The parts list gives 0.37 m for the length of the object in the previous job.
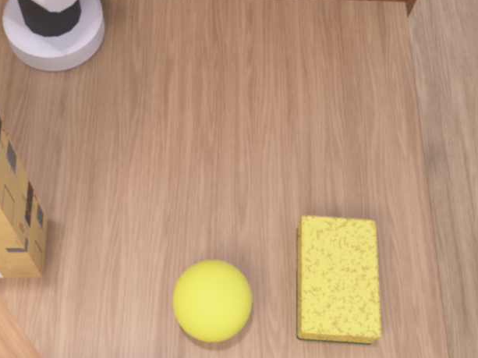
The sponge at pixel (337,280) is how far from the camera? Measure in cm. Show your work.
Actual span ≈ 10.4 cm
Opposite edges: (338, 217), (338, 342)
Span in pixels = 342 − 217 = 125 px
Focal length ≈ 760 px
Depth = focal length × actual span ÷ span in pixels = 760 × 10.4 ÷ 125 = 63.2 cm
